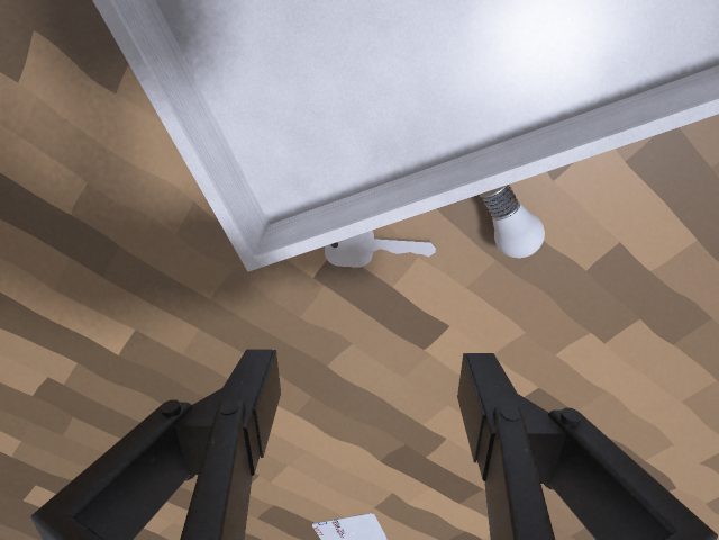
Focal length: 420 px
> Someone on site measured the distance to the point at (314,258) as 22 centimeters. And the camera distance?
22 centimeters
